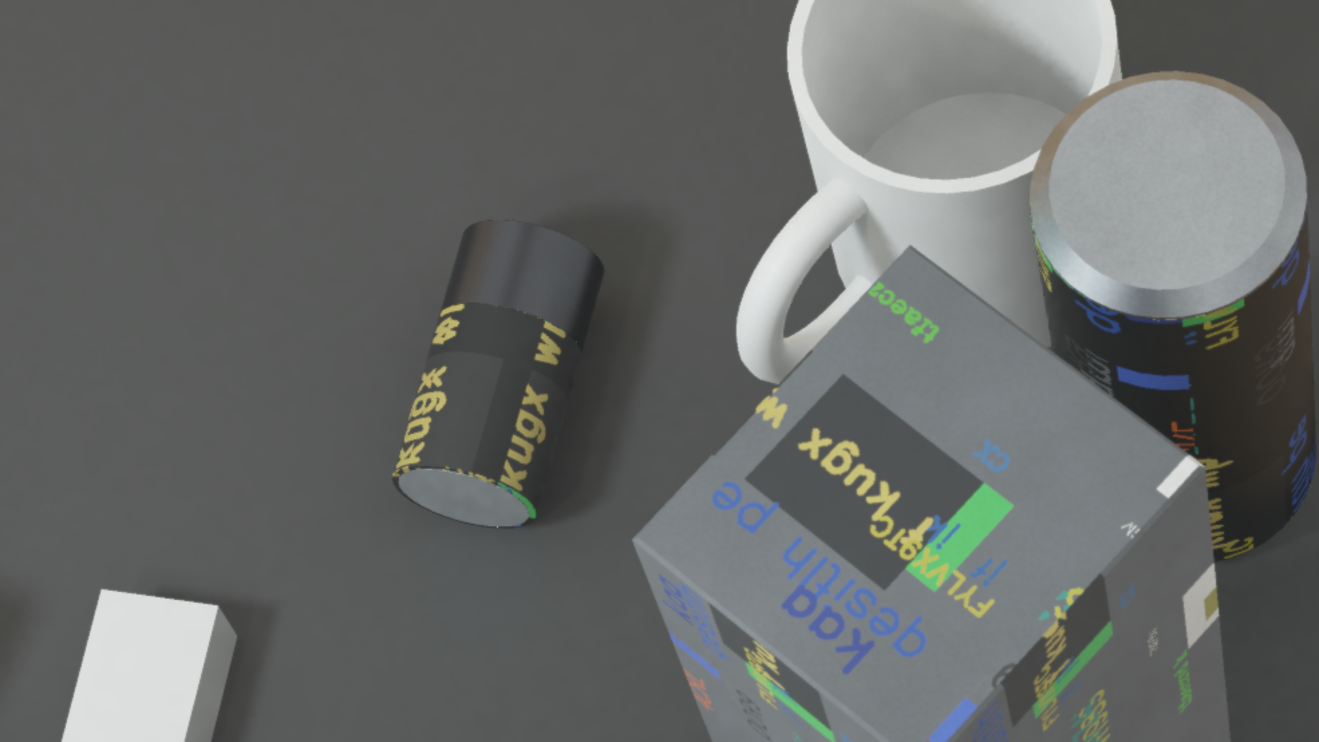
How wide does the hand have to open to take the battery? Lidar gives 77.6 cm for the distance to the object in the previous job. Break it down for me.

Distance from the camera ≈ 100.5 cm
Opposite edges: (428, 353), (570, 393)
Apparent span = √((570 - 428)² + (393 - 353)²) = 148 px
Focal length ≈ 4560 px
Real span = distance from the camera × apparent span / focal length = 100.5 × 148 / 4560 = 3.3 cm
